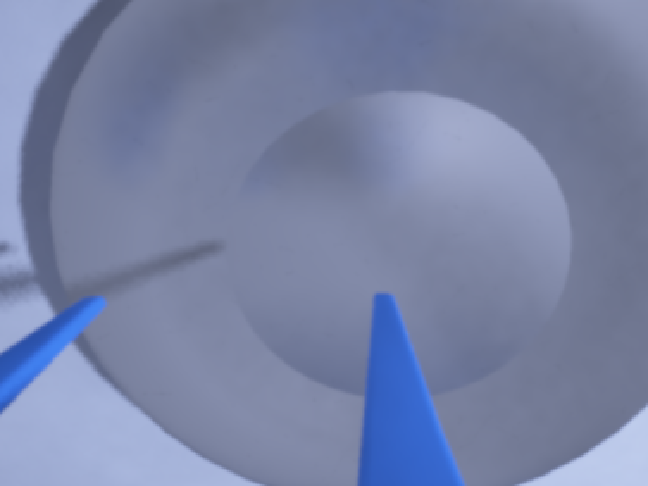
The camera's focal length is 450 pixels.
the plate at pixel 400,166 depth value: 16 cm
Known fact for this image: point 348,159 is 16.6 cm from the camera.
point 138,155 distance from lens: 16.3 cm
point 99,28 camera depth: 16.3 cm
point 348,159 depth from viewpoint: 16.6 cm
